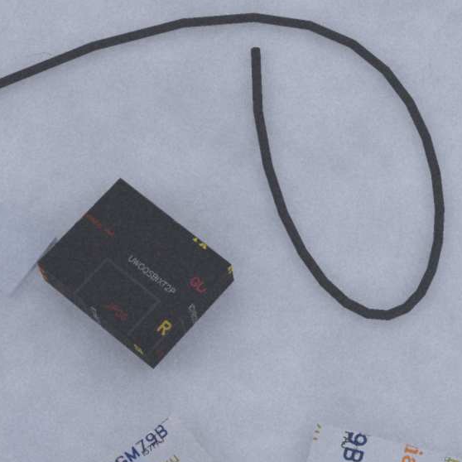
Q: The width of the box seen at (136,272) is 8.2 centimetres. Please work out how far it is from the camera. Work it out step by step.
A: Real size: about 8.2 cm (given)
Edges: (76, 222), (197, 321)
Size in pixels = sqrt((197 - 76)^2 + (321 - 222)^2) = 156 px
Focal length: about 1510 px
Distance = focal length * real size / size in pixels = 1510 * 8.2 / 156 = 79.4 cm
